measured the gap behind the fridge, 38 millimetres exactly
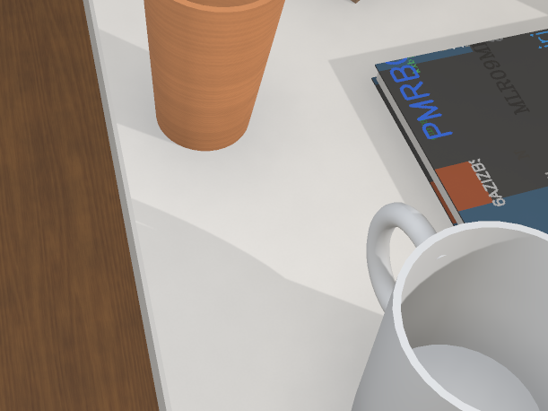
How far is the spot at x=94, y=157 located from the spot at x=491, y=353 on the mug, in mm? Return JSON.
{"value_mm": 1218}

